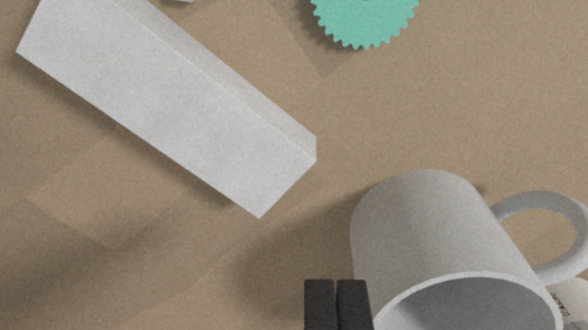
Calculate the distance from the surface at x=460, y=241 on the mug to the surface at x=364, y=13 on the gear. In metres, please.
0.113
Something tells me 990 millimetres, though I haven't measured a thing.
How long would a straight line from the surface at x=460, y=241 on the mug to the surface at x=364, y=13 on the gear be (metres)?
0.113
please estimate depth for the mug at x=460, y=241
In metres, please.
0.174
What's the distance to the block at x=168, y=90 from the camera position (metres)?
0.187
